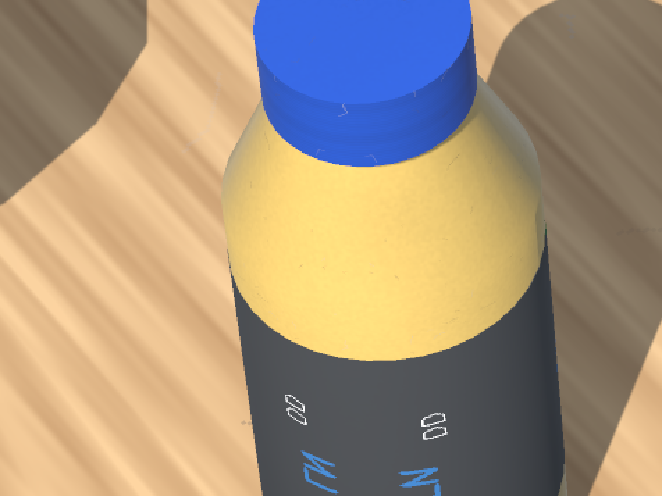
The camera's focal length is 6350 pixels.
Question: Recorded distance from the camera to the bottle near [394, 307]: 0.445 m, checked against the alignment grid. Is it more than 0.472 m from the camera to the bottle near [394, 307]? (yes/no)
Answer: No.

